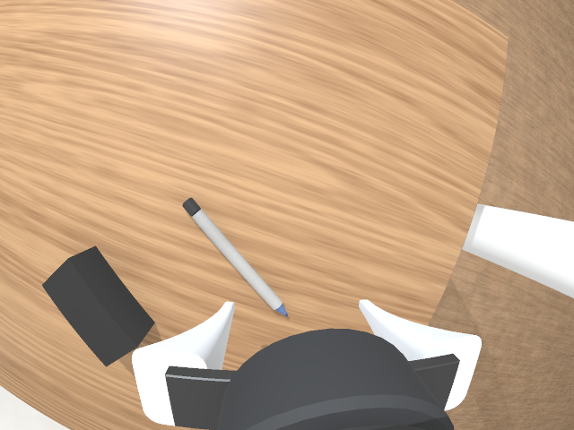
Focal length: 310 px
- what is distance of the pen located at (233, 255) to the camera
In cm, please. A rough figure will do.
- 21 cm
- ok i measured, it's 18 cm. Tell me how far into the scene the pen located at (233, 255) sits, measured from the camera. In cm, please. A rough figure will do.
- 18 cm
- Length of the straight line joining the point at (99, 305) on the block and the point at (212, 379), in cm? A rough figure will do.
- 12 cm
